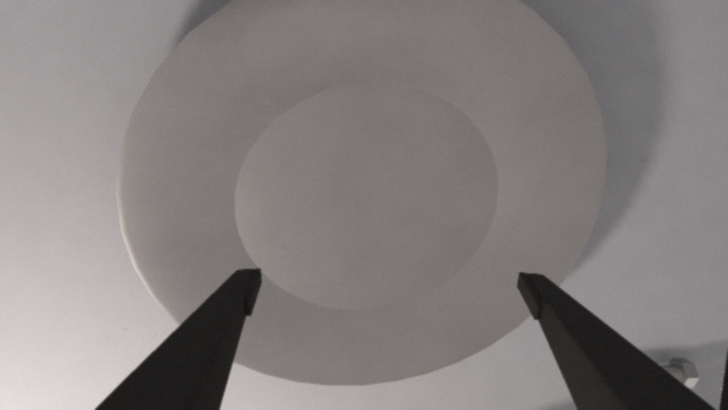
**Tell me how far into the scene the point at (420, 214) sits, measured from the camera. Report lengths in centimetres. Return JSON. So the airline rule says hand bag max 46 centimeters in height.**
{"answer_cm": 27.9}

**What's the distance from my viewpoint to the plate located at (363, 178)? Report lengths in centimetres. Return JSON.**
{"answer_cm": 26.3}

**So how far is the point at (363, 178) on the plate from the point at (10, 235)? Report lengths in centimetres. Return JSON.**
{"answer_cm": 18.7}

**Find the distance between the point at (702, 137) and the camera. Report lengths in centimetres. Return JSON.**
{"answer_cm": 27.9}

